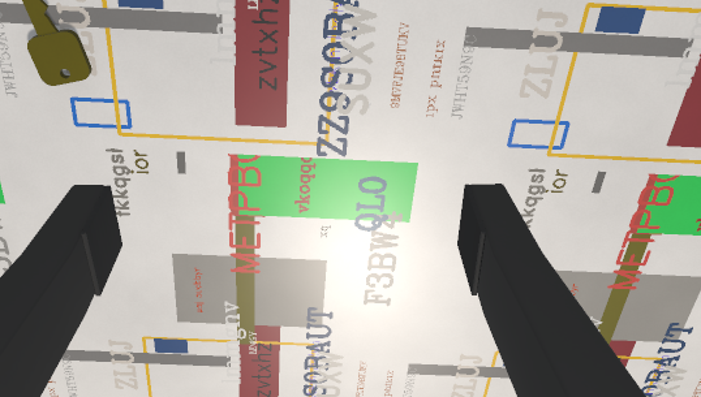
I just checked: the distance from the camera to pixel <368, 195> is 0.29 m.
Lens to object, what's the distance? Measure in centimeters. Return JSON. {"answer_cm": 29}
